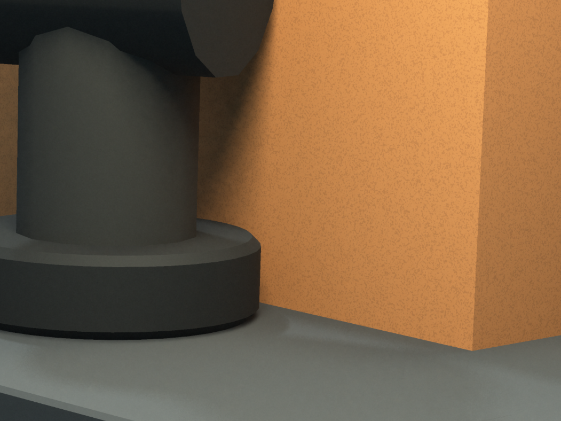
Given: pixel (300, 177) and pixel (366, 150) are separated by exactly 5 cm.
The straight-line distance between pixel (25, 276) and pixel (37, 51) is 11.1 cm.
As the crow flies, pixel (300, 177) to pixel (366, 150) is 5 cm.
